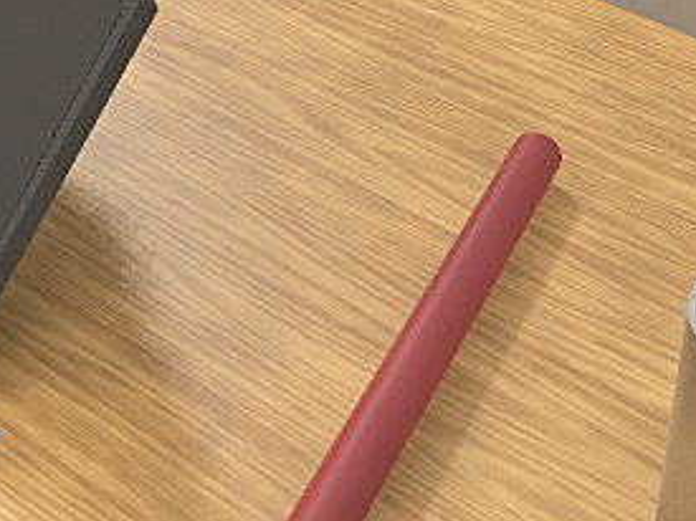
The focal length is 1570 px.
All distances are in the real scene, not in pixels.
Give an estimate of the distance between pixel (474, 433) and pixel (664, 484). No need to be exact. 9 cm
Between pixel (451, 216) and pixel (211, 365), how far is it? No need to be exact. 15 cm
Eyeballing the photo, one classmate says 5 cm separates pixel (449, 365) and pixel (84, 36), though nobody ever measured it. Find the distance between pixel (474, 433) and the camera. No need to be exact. 64 cm
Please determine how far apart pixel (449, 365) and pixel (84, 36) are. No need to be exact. 20 cm
